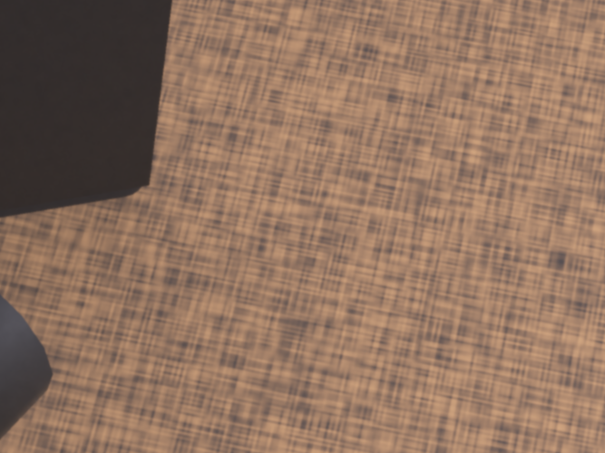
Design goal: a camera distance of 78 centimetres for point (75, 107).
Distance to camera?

Approximately 92.7 centimetres.

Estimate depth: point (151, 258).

I'd estimate 100.4 centimetres.

